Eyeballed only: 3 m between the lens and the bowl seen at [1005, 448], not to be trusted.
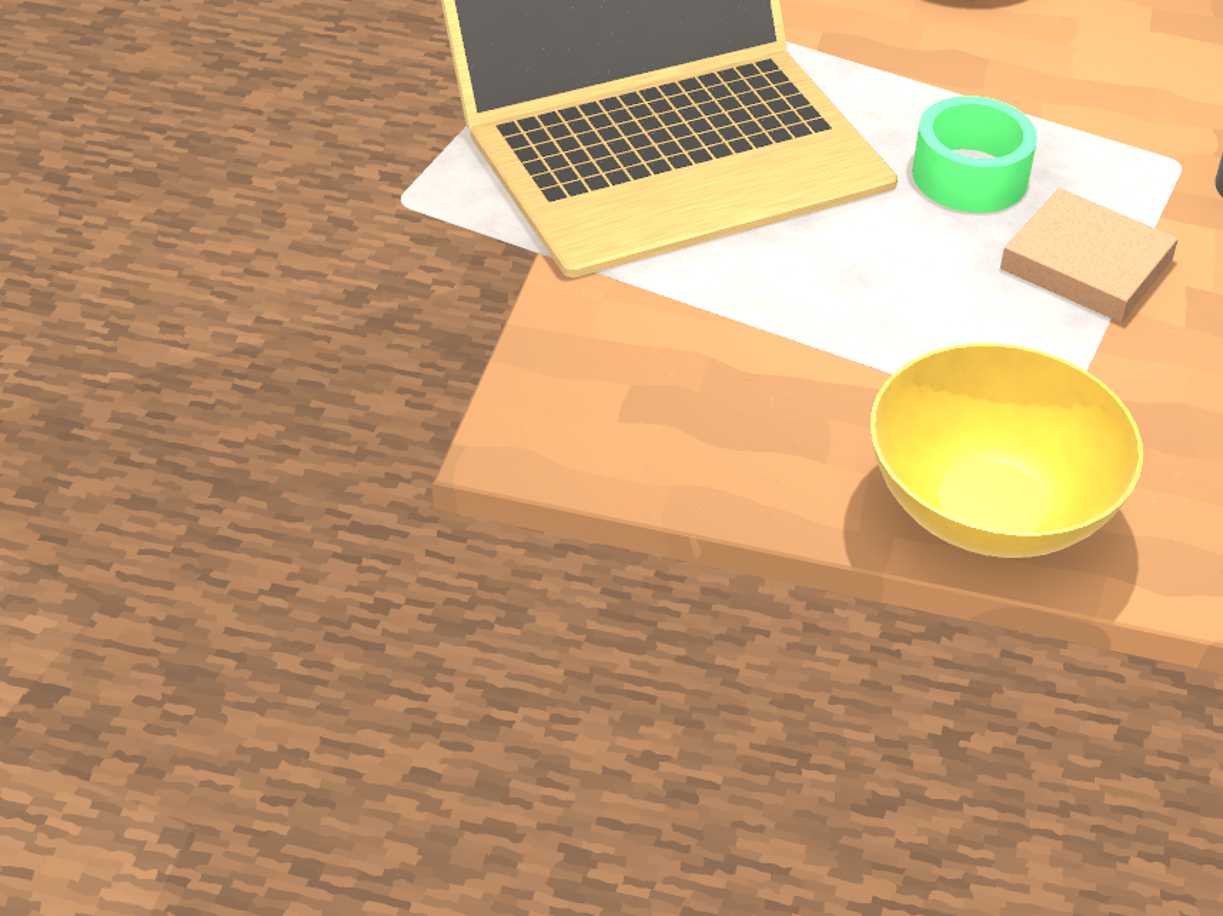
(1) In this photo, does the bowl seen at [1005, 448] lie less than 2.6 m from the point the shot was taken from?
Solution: yes
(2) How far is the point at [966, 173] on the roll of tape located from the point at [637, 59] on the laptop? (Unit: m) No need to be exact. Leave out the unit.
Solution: 0.3
